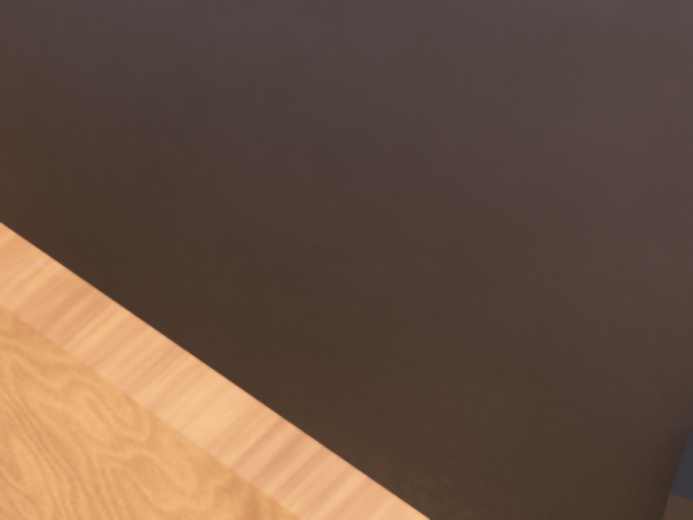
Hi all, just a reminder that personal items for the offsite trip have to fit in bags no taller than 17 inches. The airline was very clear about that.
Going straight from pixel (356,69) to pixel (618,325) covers 4.6 inches.
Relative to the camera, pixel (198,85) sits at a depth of 22.6 inches.
